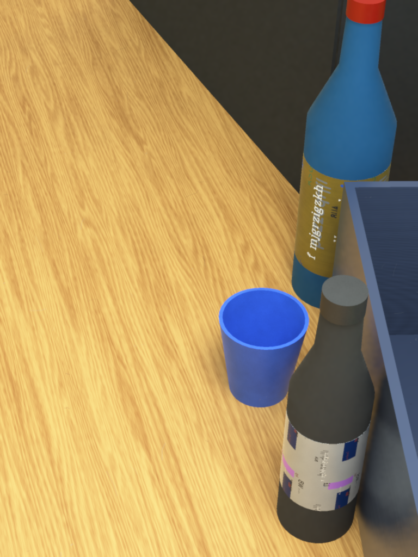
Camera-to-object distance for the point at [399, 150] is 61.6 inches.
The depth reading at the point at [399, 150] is 61.6 inches.
